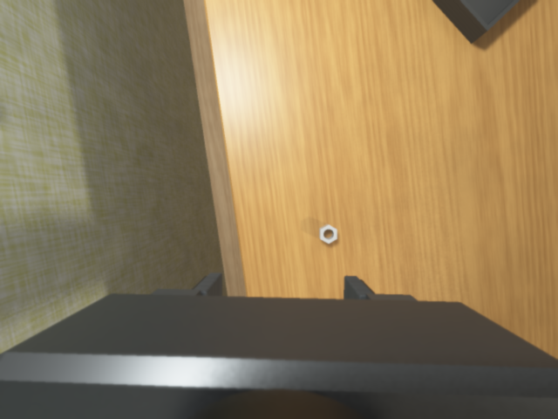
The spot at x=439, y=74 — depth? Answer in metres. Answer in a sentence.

Relative to the camera, the spot at x=439, y=74 sits at a depth of 0.23 m.

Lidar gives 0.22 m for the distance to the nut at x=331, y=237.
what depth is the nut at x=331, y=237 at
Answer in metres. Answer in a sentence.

The depth of the nut at x=331, y=237 is 0.22 m.

